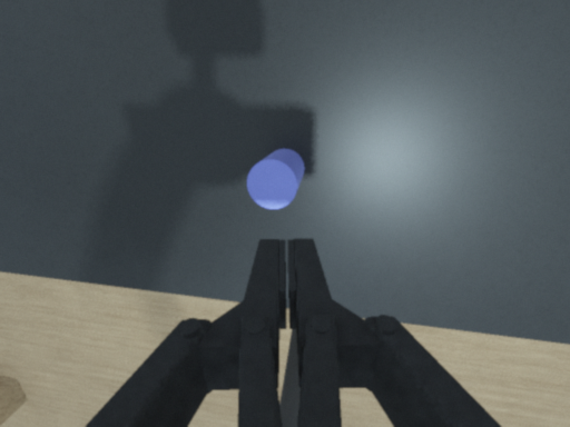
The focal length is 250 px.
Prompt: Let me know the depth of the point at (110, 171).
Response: ~0.281 meters

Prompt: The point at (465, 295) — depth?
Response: ~0.269 meters

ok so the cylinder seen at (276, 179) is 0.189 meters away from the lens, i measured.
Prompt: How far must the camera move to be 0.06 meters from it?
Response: 0.129 meters

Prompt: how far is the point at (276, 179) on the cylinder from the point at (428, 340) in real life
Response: ~1.394 meters

